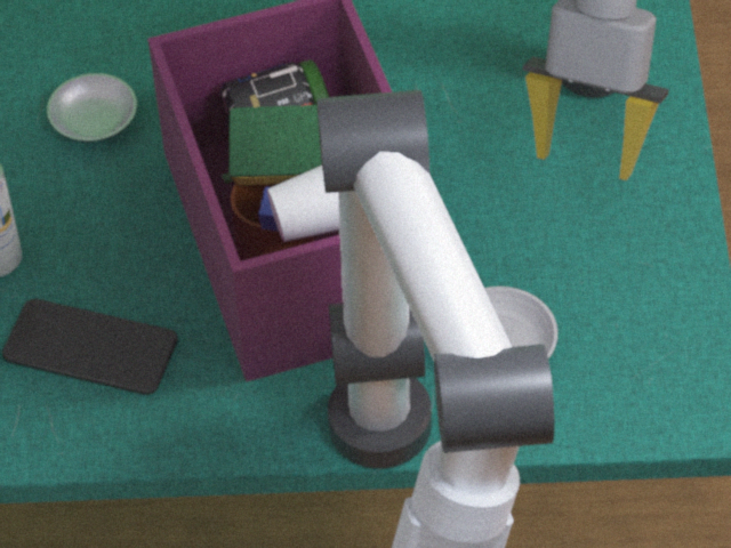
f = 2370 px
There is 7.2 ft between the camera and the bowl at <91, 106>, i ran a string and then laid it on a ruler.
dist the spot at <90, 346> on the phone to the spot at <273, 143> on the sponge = 0.8 ft
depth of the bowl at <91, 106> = 7.2 ft
